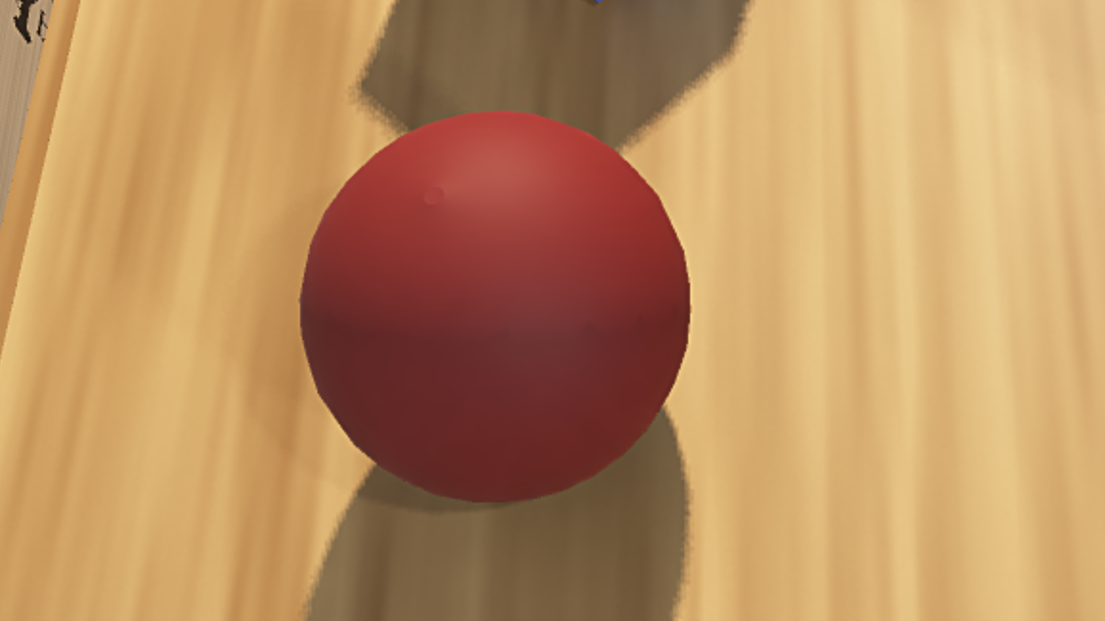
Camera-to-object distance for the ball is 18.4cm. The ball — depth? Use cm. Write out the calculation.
Depth ~ 18.4 cm (given)
There's nothing to calculate: the depth is 18.4 cm.
